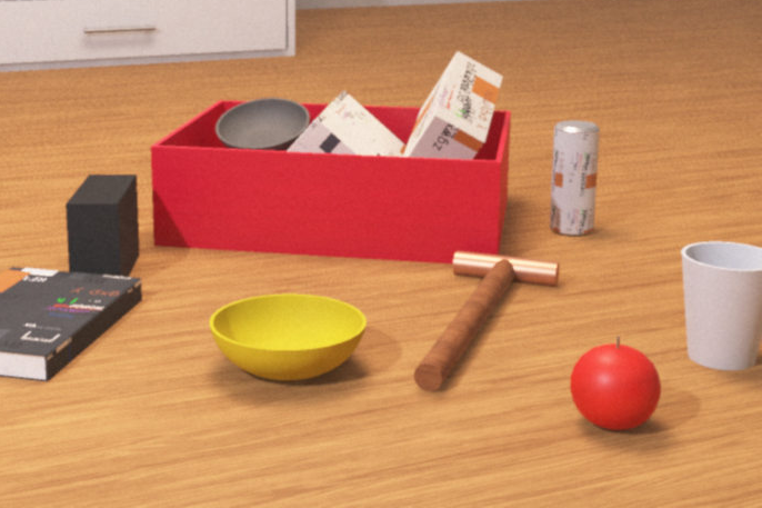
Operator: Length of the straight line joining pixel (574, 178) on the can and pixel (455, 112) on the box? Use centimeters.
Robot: Approximately 16.5 cm.
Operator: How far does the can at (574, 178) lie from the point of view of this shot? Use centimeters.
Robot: Approximately 143.8 cm.
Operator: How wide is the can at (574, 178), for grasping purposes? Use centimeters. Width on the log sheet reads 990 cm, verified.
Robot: About 5.1 cm, going by the photo. Is 990 cm a typo?
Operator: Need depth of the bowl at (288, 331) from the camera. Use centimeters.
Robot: Approximately 111.7 cm.
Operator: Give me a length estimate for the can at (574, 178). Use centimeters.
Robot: Approximately 13.8 cm.
